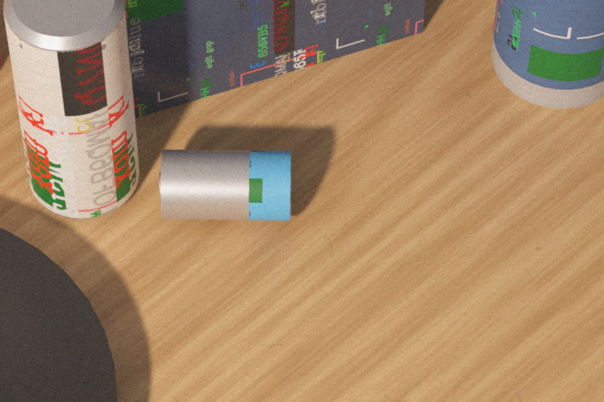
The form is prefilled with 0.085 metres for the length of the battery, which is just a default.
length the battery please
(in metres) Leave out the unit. 0.062
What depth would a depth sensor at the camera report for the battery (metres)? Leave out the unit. 1.064
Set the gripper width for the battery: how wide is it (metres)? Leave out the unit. 0.033
